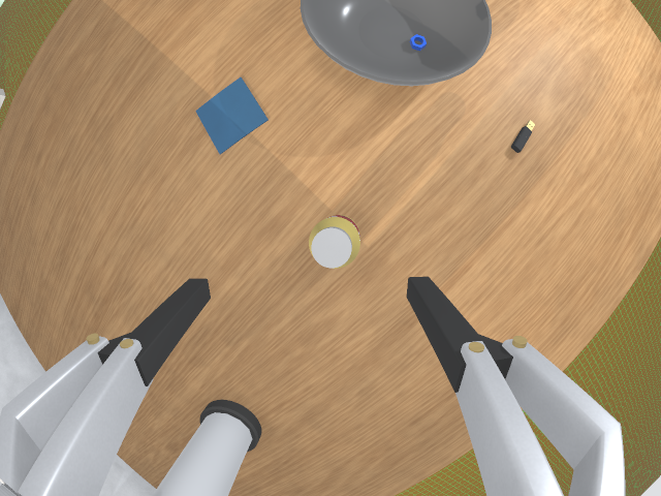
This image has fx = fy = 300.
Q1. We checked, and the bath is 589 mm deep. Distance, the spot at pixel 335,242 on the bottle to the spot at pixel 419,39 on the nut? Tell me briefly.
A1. Straight line: 251 mm.

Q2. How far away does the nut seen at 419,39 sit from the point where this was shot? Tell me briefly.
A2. 270 mm from the camera.

